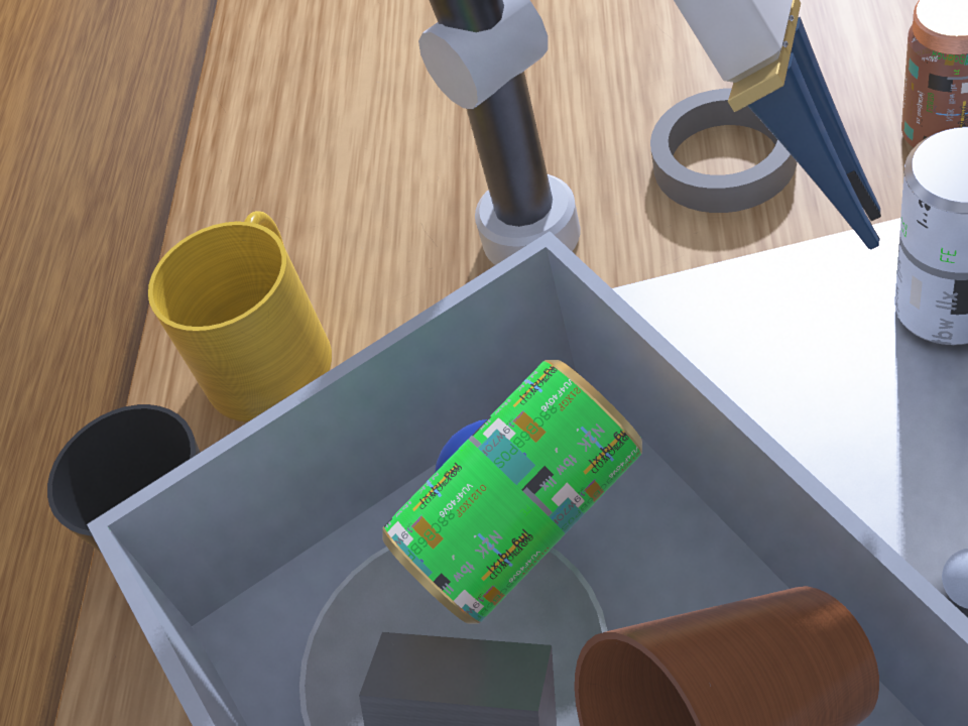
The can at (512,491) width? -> about 6.4 cm
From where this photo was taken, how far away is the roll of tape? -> about 86.1 cm
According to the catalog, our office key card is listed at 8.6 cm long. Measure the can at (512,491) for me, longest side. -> about 12 cm
